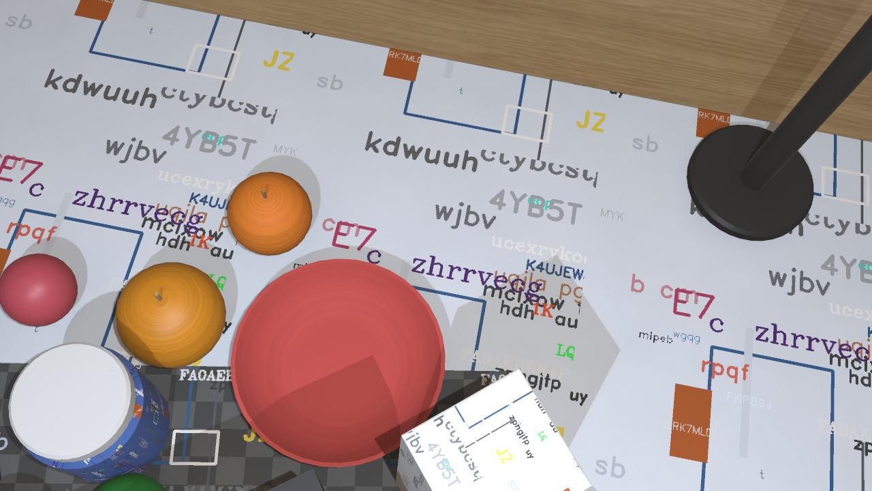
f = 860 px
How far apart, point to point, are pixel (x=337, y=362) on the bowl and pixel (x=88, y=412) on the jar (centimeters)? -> 18.3 cm
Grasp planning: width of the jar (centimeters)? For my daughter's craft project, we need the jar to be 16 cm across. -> 7.9 cm
